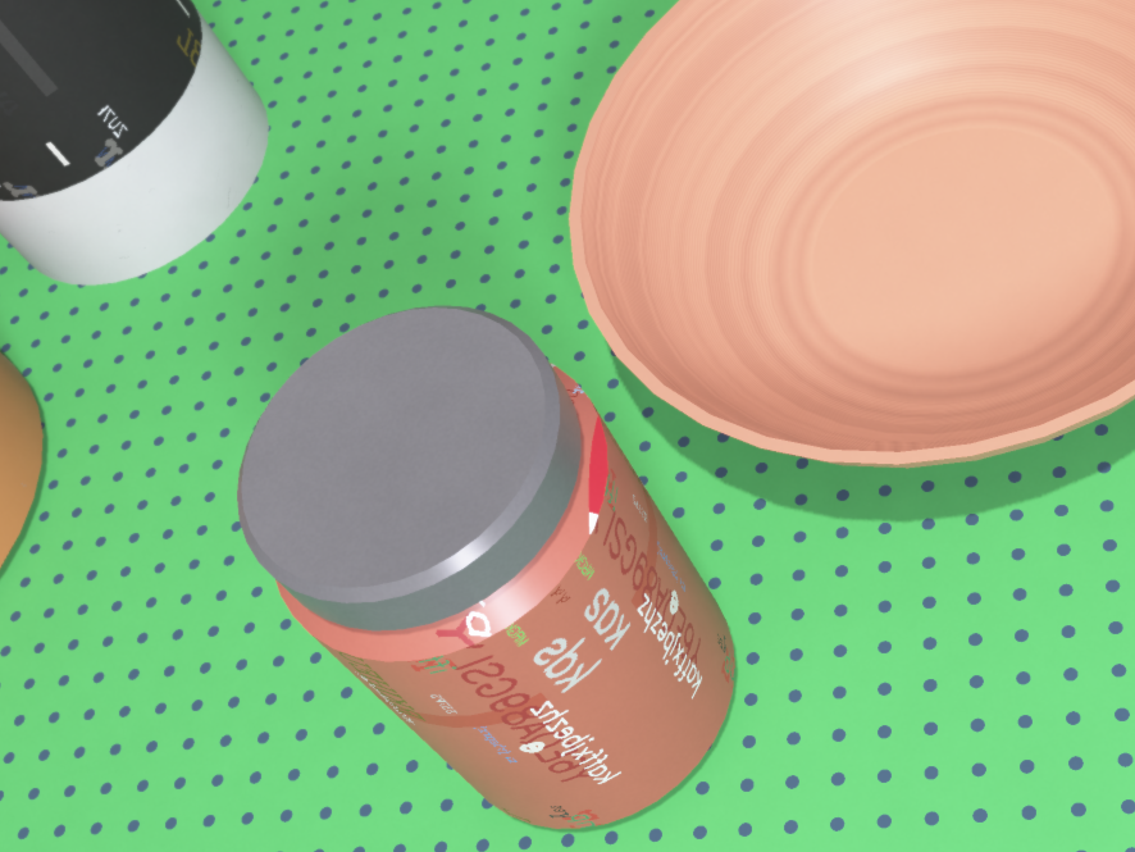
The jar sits 316 mm from the camera.
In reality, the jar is 66 mm wide.
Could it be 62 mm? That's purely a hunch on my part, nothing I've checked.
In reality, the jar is 66 mm wide.
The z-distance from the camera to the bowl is 471 mm.
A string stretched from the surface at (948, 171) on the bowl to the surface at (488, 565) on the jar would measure 205 mm.
